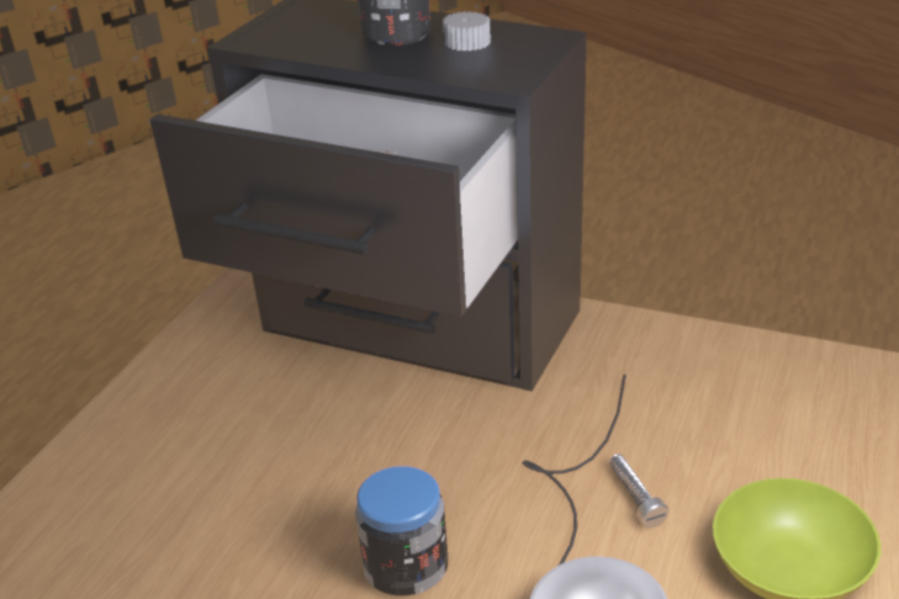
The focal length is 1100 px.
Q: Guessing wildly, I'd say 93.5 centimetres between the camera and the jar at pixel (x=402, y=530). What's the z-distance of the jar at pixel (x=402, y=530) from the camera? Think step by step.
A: Physical span ≈ 11.5 cm
Edge pixels: (394, 468), (410, 595)
Span in the image = √((410 - 394)² + (595 - 468)²) = 128 px
Depth = focal length × physical span / span in the image = 1100 × 11.5 / 128 = 98.8 cm
